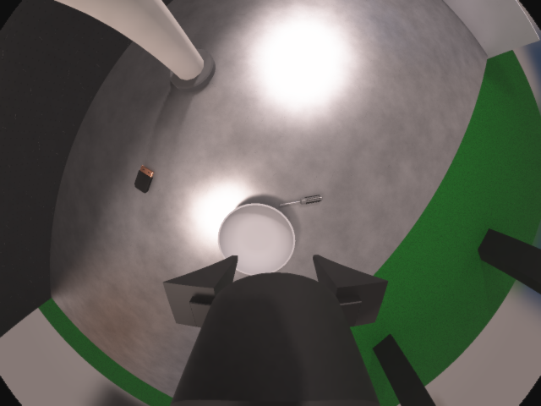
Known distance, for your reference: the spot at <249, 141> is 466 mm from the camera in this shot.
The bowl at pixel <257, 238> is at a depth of 503 mm.
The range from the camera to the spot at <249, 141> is 466 mm.
